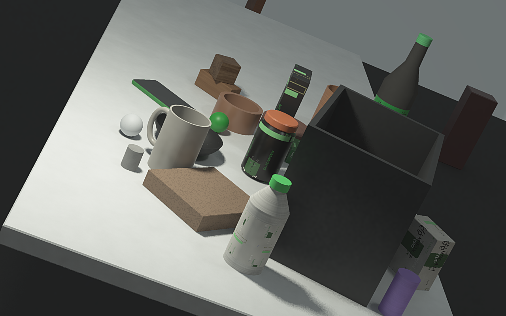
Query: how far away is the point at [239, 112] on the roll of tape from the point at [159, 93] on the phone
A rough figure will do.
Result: 16 centimeters.
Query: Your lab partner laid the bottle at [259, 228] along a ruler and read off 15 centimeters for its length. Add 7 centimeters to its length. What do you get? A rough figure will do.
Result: 22 centimeters.
